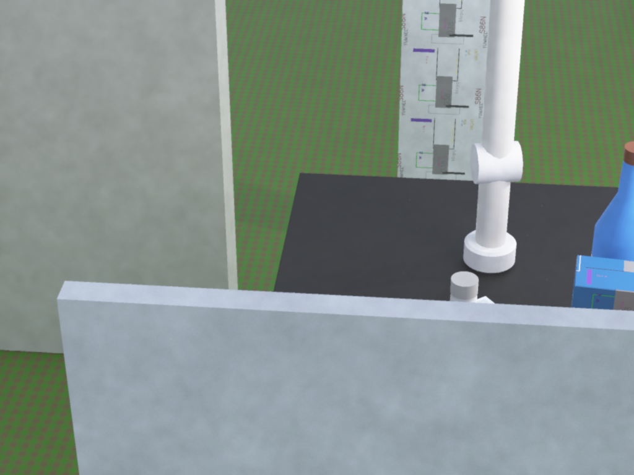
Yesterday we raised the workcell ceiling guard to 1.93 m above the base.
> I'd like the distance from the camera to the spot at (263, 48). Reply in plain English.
I'd say 4.14 m.
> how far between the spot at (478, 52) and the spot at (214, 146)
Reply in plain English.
Around 0.65 m.
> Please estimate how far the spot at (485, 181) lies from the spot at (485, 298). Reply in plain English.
About 0.16 m.
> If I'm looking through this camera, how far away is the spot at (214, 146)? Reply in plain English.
Its depth is about 2.58 m.
